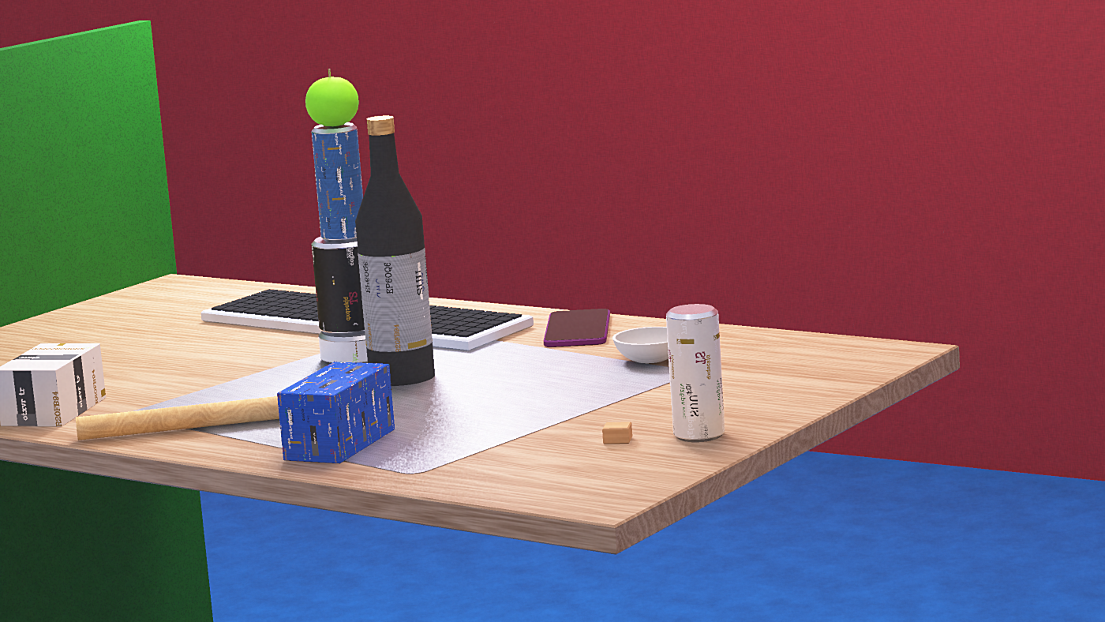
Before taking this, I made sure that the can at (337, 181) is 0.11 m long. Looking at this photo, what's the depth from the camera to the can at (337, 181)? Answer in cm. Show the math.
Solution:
True size = 11.0 cm (your figure)
Edges: (334, 127), (344, 241)
Size in pixels = √((344 - 334)² + (241 - 127)²) = 114 px
Focal length ≈ 2630 px
Depth = focal length × true size / size in pixels = 2630 × 11.0 / 114 = 253.8 cm
